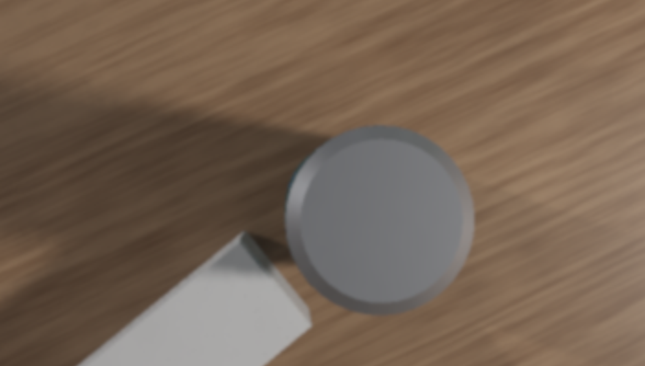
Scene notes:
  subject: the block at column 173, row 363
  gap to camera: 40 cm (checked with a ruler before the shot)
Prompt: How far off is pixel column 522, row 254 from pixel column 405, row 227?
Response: Pixel column 405, row 227 and pixel column 522, row 254 are 17.1 cm apart.

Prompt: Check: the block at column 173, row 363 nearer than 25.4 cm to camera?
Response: No.

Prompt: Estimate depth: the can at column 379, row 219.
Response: The camera is separated from the can at column 379, row 219 by 30.5 cm.

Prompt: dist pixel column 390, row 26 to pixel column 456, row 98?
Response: Measured in 3D, the distance from pixel column 390, row 26 to pixel column 456, row 98 is 4.6 cm.

